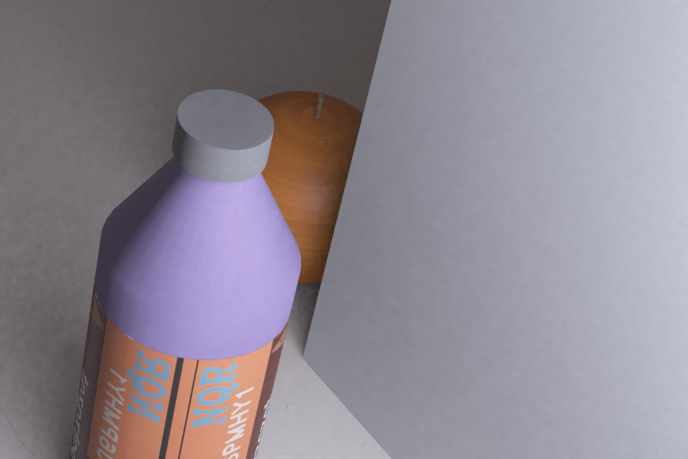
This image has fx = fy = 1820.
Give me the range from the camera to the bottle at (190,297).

56.7 centimeters

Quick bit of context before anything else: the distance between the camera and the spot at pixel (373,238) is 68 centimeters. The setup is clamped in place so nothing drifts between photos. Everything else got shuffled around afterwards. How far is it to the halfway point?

34 centimeters

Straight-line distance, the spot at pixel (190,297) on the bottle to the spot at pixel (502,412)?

13.7 centimeters

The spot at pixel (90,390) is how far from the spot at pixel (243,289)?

7.7 centimeters

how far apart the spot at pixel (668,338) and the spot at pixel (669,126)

6.9 centimeters

